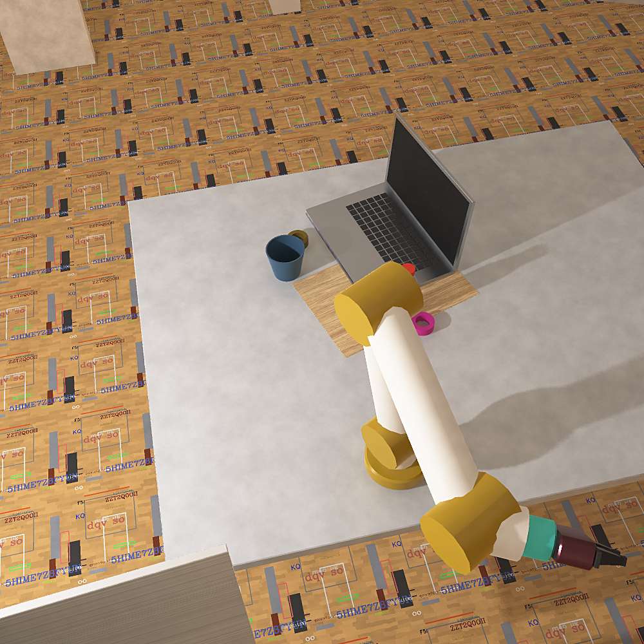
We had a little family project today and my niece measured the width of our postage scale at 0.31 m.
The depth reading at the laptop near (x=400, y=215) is 1.96 m.
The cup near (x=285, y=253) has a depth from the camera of 1.87 m.
